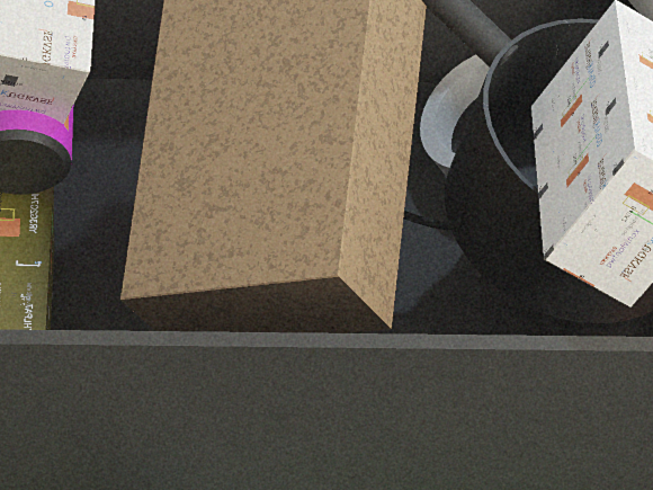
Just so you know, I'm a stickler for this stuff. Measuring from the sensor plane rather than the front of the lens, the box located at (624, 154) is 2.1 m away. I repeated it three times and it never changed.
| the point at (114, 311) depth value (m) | 2.43 |
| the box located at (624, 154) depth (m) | 2.1 |
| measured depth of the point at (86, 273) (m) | 2.45 |
